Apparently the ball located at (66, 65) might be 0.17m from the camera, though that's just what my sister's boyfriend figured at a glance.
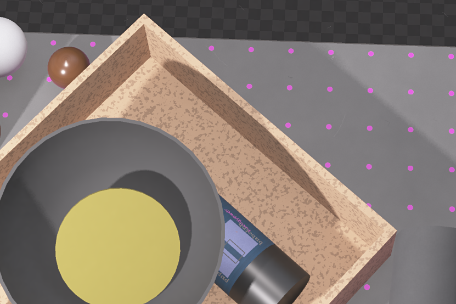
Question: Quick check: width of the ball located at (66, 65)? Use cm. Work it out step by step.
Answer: Distance ≈ 131.5 cm
Edge pixels: (50, 78), (80, 50)
Size in the image = √((80 - 50)² + (78 - 50)²) = 41 px
Focal length ≈ 1430 px
Physical size = distance × size in the image / focal length = 131.5 × 41 / 1430 = 3.8 cm
